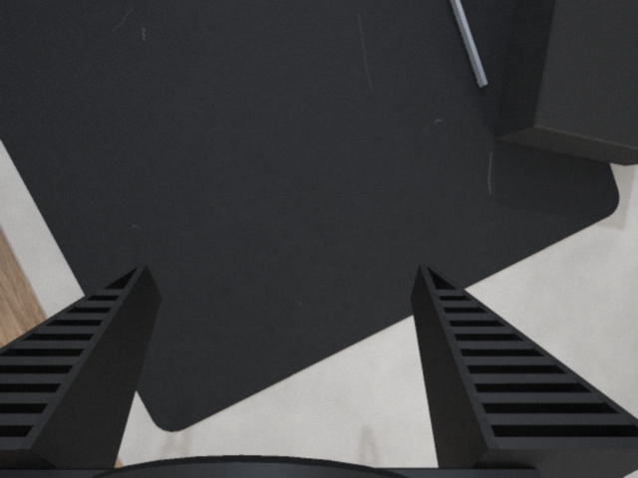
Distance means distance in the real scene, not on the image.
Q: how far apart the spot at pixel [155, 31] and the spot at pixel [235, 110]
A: Roughly 4.5 cm.
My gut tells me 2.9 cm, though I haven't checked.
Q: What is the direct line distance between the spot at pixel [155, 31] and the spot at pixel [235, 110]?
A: Roughly 4.5 cm.
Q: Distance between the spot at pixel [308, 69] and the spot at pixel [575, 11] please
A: Roughly 11.6 cm.
